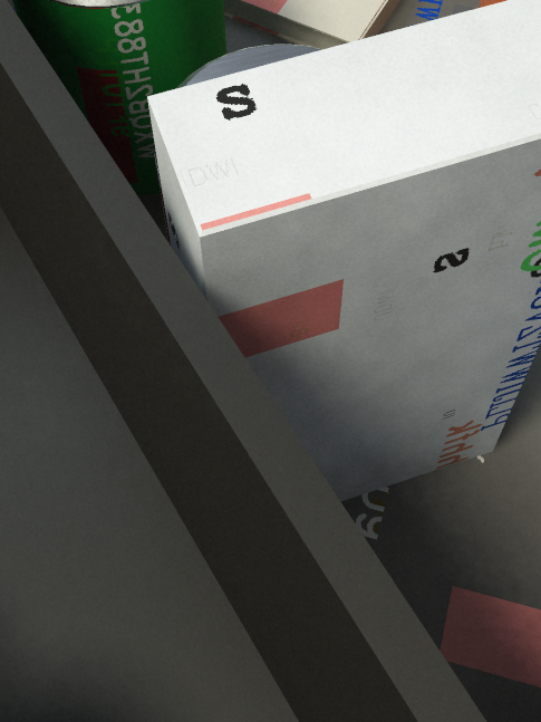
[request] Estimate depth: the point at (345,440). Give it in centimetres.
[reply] 32 centimetres
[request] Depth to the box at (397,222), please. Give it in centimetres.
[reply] 22.3 centimetres
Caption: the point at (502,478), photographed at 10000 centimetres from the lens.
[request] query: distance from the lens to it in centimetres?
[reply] I think there's been a mix-up: it looks like 37.3 centimetres, not 10000 centimetres.
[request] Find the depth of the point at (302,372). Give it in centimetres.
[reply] 27 centimetres
